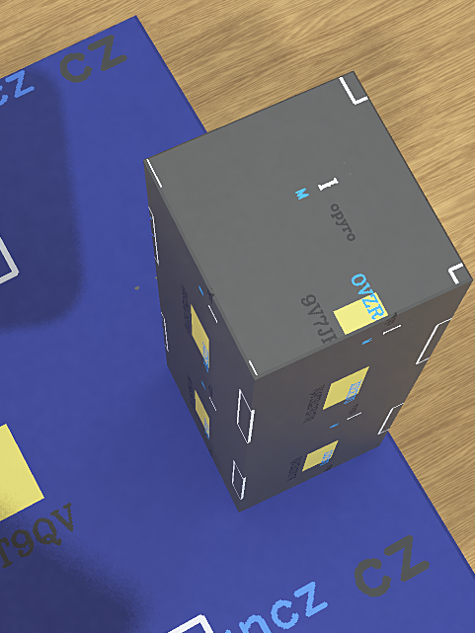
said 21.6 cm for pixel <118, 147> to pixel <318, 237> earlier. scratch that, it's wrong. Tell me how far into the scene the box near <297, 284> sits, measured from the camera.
33.4 cm
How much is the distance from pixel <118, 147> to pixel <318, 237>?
24.5 cm
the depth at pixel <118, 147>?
56.5 cm
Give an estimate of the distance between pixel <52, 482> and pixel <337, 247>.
22.3 cm
